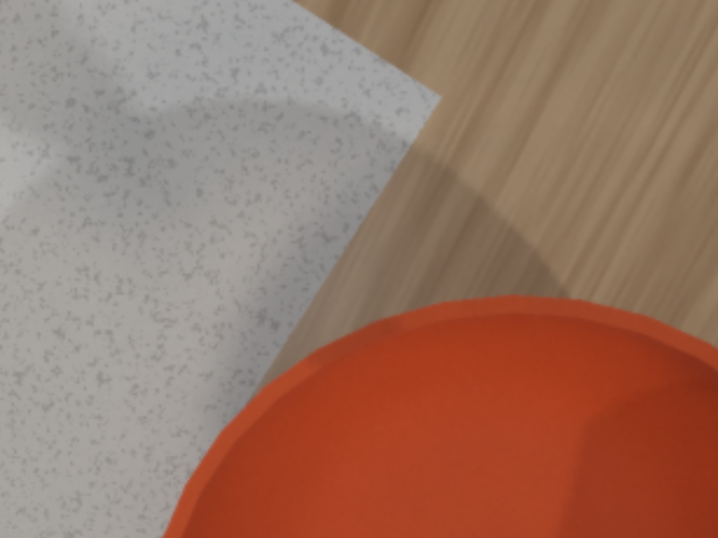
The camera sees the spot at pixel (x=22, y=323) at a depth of 0.21 meters.
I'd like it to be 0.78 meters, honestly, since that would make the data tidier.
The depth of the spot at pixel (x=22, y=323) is 0.21 meters.
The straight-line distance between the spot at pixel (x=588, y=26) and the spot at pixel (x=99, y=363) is 0.13 meters.
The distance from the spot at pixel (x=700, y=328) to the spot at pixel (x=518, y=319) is 0.06 meters.
